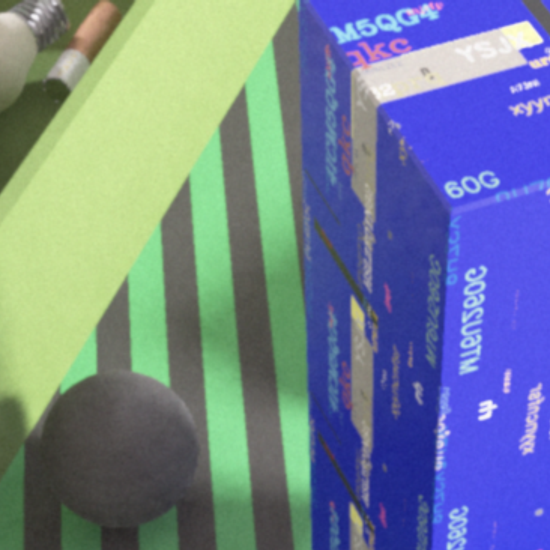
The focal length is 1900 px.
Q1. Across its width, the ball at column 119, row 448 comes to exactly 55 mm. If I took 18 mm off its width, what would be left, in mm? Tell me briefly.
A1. That comes to 37 mm.

